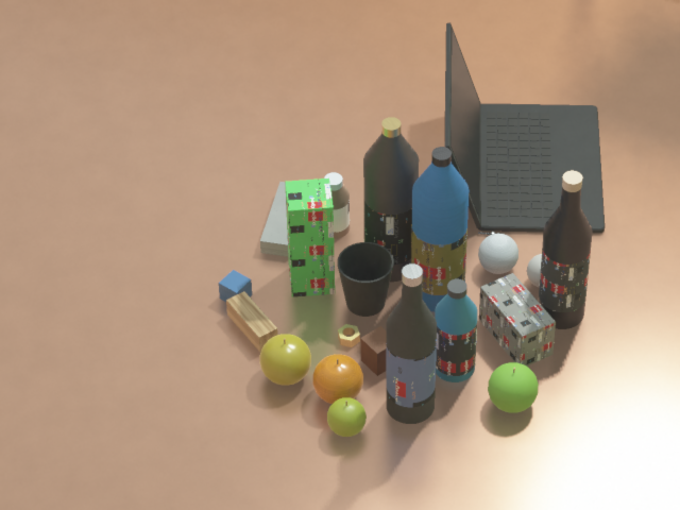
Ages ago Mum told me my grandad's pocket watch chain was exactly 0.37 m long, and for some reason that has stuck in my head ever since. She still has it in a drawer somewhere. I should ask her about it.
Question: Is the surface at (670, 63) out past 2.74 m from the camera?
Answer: Yes.

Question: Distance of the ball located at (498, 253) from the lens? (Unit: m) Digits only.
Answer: 3.49

